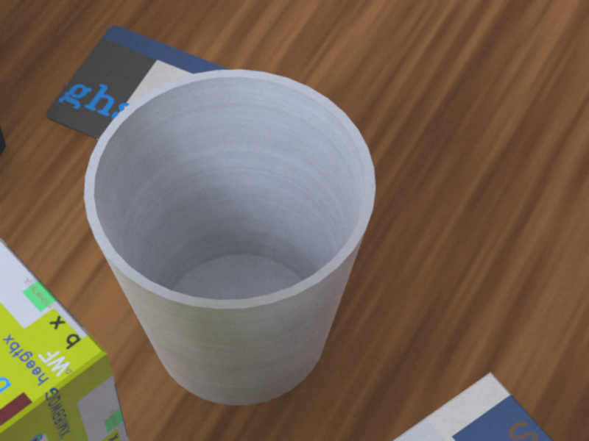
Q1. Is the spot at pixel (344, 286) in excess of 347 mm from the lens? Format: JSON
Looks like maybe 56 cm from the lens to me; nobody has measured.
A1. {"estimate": true}

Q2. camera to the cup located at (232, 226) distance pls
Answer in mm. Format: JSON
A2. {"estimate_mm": 503}

